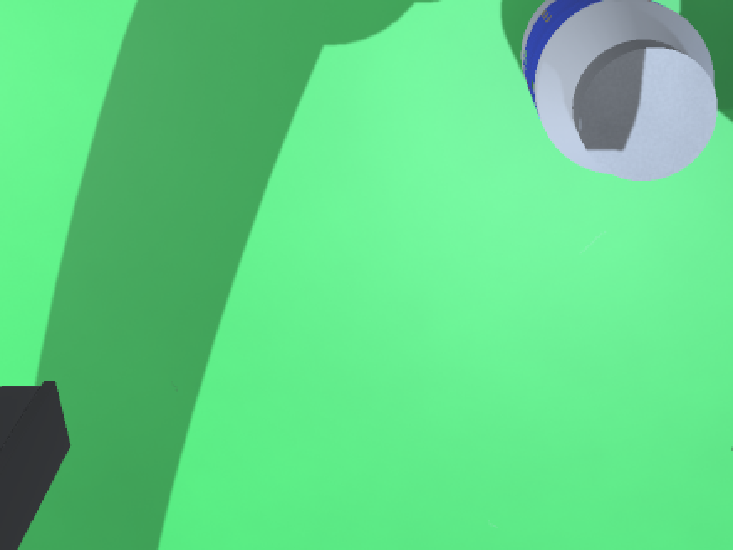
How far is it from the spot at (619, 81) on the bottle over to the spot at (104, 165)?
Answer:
19.3 centimeters
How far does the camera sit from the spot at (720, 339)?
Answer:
30.8 centimeters
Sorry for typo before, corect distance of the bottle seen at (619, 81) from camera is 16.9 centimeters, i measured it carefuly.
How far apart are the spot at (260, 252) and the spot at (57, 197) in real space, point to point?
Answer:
7 centimeters
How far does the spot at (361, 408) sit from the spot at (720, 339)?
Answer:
12.7 centimeters
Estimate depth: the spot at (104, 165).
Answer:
28.2 centimeters
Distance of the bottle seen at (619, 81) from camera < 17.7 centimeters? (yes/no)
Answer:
yes
